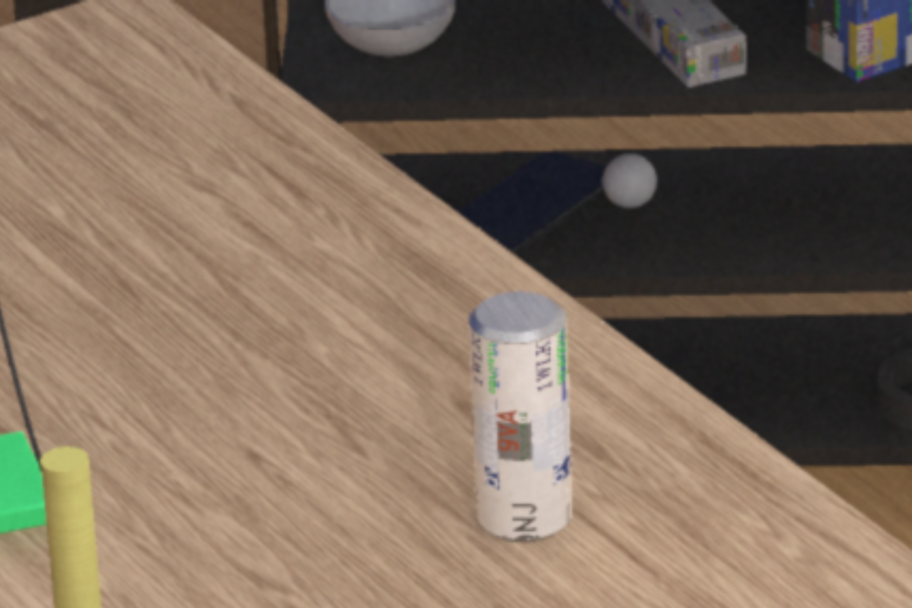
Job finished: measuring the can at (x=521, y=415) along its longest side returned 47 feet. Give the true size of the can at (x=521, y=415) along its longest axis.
About 0.5 feet, going by the photo. Is 47 feet a typo?
